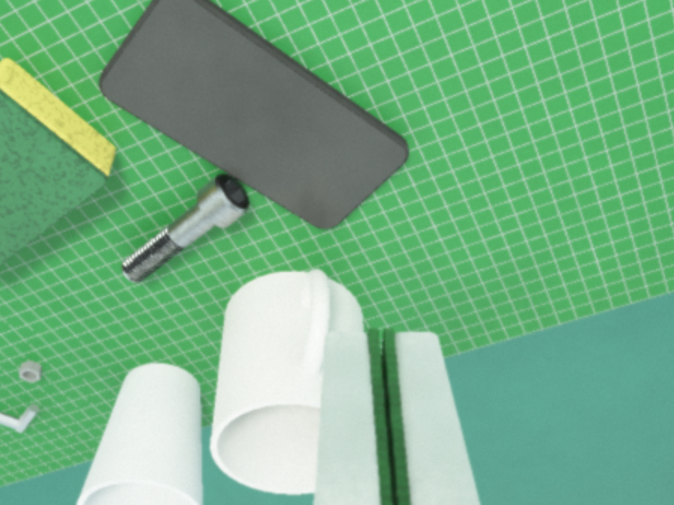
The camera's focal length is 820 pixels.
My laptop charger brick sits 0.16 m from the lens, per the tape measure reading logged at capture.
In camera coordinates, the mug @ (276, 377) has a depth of 0.42 m.
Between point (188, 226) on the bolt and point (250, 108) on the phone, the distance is 0.075 m.
